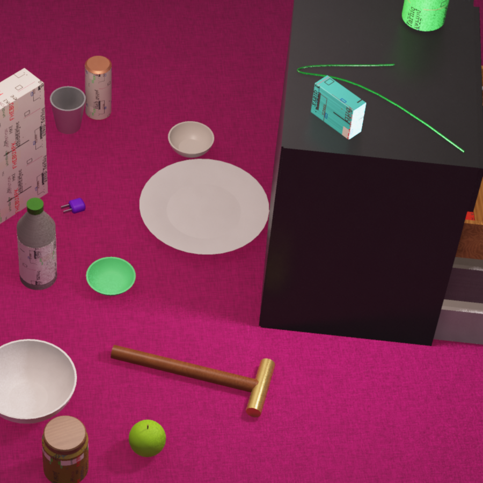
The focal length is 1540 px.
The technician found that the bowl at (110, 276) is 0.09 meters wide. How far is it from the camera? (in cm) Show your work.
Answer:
Physical size = 9.0 cm (given)
Endpoints: (86, 276), (135, 276)
Size in the image = 135 - 86 = 49 px
Distance from the camera = focal length · physical size / size in the image = 1540 · 9.0 / 49 = 282.9 cm
